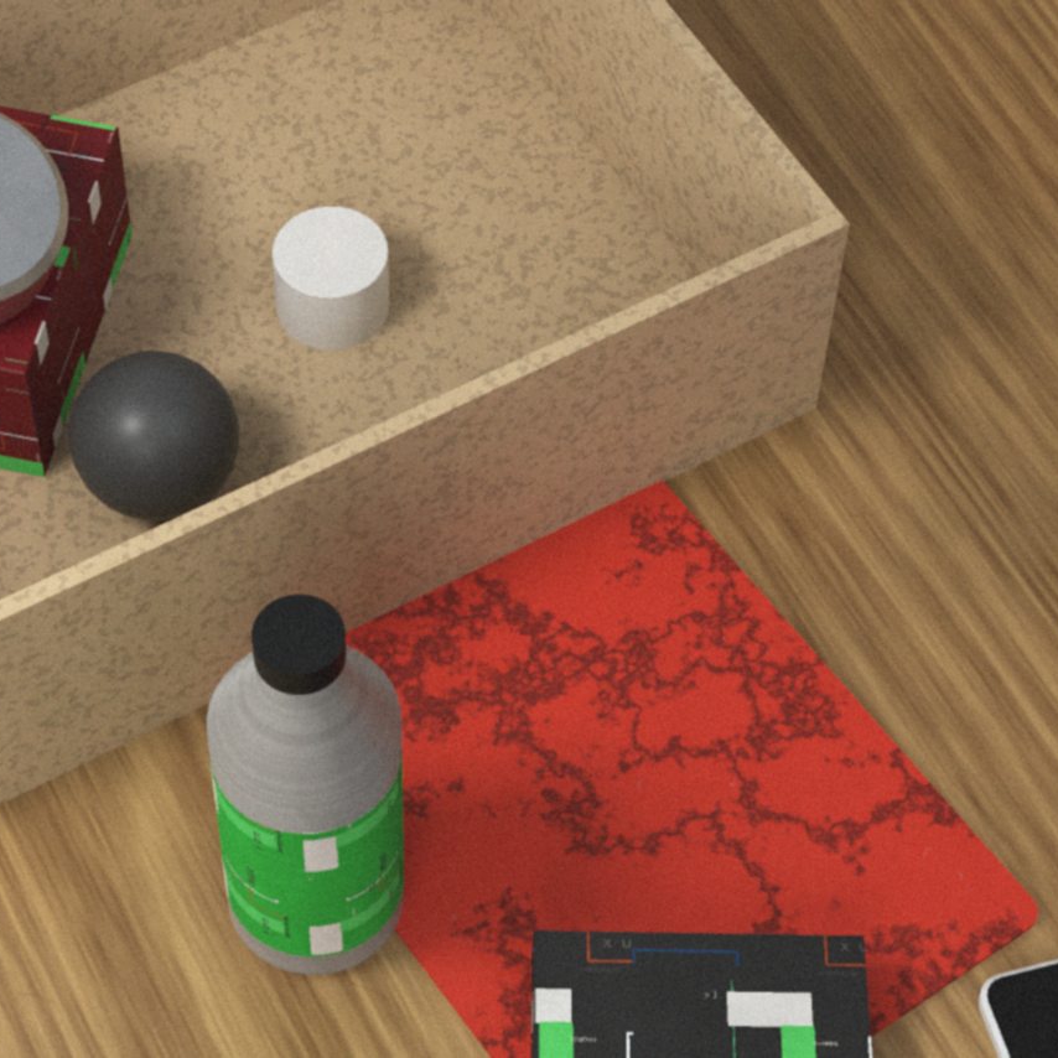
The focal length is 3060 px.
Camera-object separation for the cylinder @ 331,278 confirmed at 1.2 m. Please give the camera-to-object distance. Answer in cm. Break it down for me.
Depth = 120.0 cm (as stated)
No estimate is needed, so the answer is 120.0 cm.
